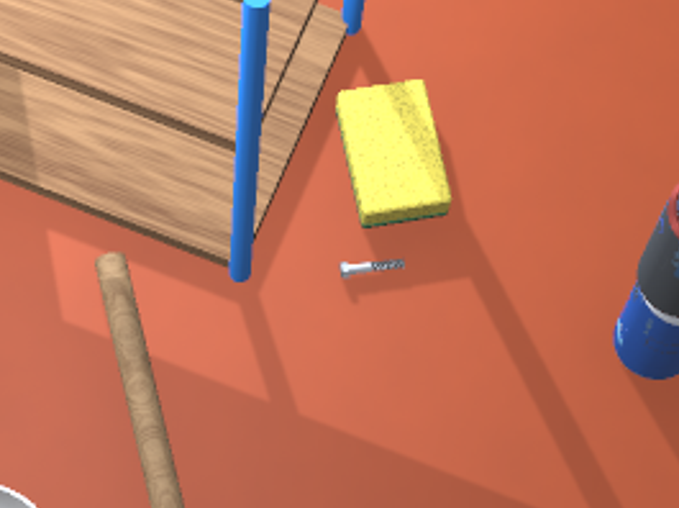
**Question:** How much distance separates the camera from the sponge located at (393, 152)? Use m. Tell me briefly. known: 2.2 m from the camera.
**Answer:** The camera is 2.2 m from the sponge located at (393, 152).

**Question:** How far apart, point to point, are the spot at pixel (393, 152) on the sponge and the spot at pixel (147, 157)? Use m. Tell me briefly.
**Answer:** 0.24 m

